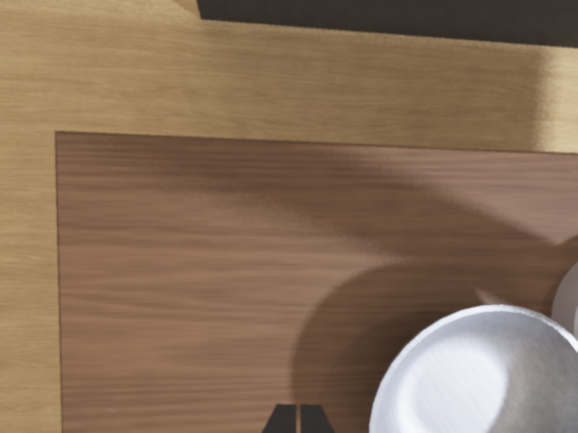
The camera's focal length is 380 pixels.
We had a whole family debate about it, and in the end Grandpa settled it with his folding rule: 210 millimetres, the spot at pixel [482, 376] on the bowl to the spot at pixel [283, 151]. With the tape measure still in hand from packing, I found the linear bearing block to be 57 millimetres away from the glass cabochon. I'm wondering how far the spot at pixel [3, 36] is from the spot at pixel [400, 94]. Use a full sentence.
From the spot at pixel [400, 94] to the spot at pixel [3, 36] it is 1067 millimetres.

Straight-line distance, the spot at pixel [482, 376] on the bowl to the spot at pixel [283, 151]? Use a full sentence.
The Euclidean distance from the spot at pixel [482, 376] on the bowl to the spot at pixel [283, 151] measures 210 millimetres.

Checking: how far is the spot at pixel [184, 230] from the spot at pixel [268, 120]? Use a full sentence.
In the real scene, the spot at pixel [184, 230] and the spot at pixel [268, 120] are separated by 878 millimetres, point to point.

